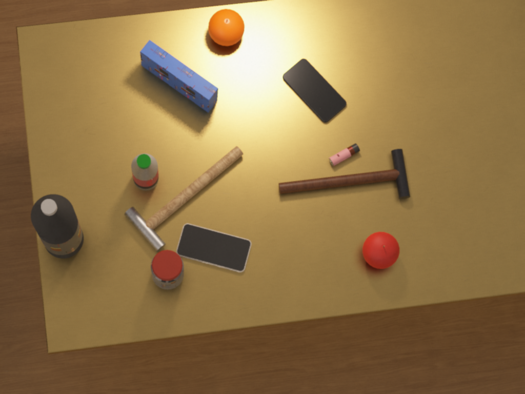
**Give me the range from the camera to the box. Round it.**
Estimated at 2.8 metres.

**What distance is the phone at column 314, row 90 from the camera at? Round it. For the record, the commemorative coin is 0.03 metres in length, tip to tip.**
2.9 metres.

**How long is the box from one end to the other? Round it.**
Around 0.2 metres, longest side.

